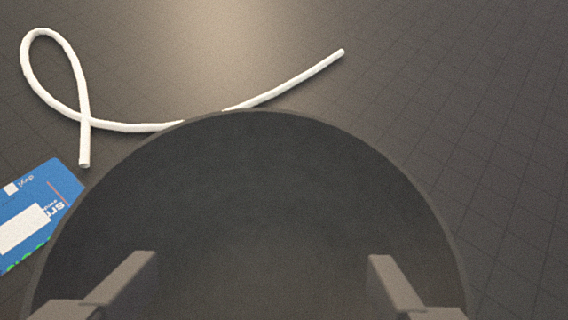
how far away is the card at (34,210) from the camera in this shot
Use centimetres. 17.8 cm.
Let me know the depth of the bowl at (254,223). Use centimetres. 17.8 cm.
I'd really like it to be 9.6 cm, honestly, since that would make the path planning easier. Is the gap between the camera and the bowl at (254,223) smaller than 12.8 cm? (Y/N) N.
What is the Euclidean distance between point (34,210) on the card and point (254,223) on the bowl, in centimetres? 13.4 cm.
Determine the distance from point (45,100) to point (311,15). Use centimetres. 26.6 cm.
